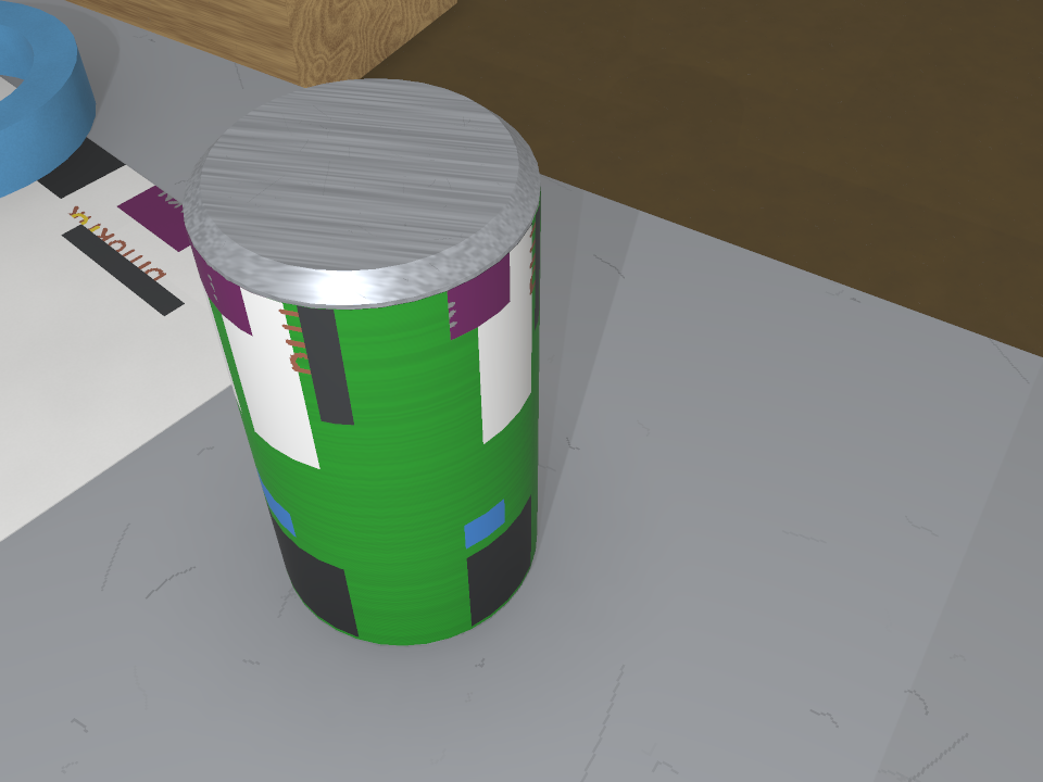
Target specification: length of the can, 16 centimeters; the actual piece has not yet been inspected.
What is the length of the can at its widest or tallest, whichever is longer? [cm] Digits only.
13.1

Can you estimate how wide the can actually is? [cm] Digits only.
6.3

